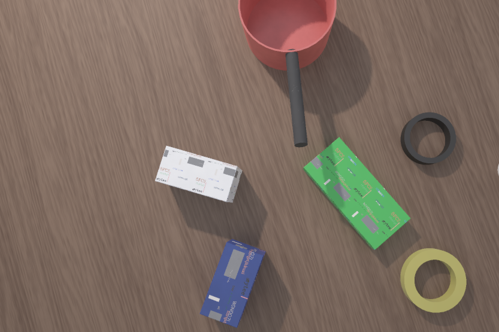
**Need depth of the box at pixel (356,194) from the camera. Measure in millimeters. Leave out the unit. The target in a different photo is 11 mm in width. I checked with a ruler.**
700

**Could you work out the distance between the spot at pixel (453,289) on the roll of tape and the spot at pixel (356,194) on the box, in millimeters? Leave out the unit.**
248

